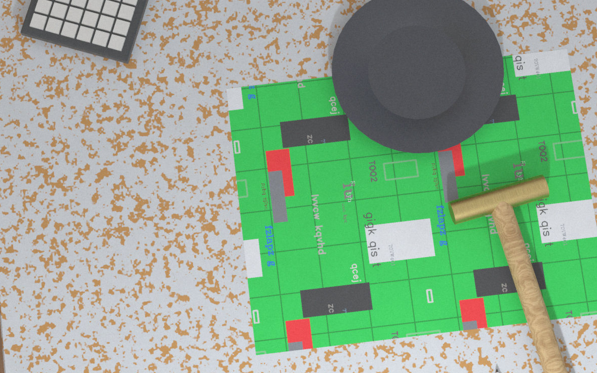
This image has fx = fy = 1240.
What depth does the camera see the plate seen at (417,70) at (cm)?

143 cm

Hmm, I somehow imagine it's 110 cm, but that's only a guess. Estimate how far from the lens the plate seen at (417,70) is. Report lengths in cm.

143 cm

